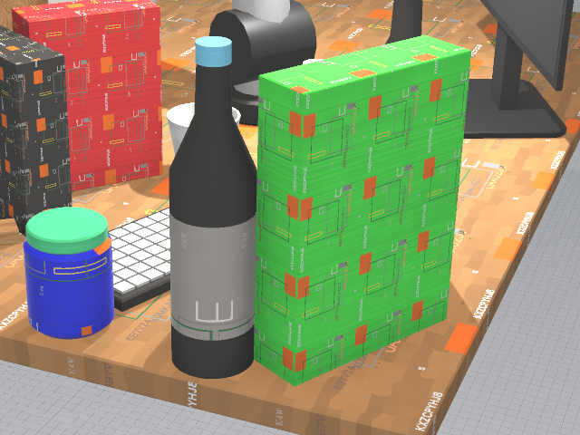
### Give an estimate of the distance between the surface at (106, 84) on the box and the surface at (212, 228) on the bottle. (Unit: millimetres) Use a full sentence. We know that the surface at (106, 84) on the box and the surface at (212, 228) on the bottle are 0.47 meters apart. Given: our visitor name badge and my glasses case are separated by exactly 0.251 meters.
Measured point to point, the surface at (106, 84) on the box and the surface at (212, 228) on the bottle are 470 millimeters apart.

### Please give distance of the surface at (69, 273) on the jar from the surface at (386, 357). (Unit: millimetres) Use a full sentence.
Measured point to point, the surface at (69, 273) on the jar and the surface at (386, 357) are 317 millimeters apart.

